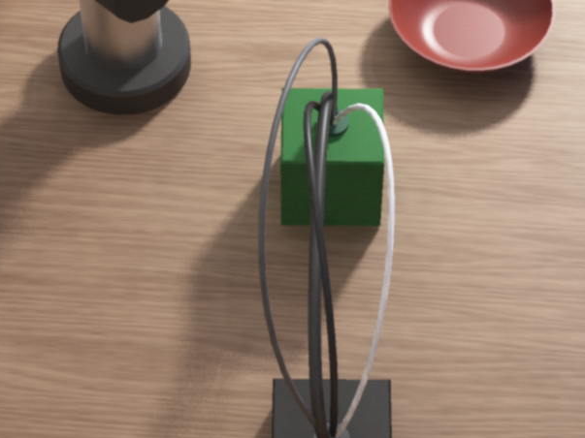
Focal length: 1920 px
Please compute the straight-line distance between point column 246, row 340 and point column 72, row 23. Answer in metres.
0.38 m
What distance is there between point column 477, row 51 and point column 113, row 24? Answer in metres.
0.36 m
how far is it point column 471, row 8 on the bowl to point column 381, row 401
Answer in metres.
0.49 m
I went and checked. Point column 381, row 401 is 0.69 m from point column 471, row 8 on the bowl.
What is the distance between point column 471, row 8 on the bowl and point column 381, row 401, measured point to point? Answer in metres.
0.69 m
